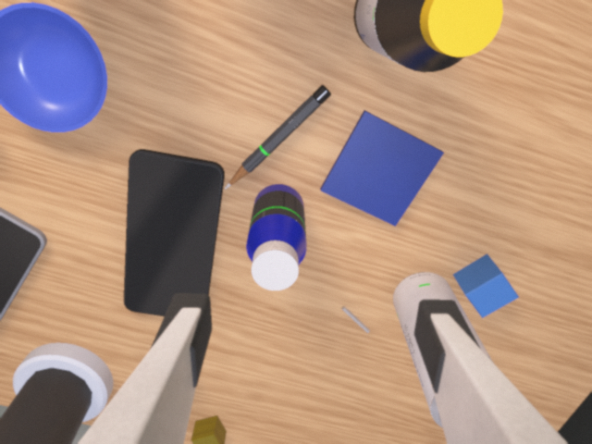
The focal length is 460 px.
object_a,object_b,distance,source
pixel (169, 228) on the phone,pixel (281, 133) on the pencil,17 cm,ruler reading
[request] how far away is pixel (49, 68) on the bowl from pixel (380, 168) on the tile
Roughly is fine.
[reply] about 35 cm
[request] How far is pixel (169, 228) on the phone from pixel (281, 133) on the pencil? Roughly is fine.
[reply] 17 cm
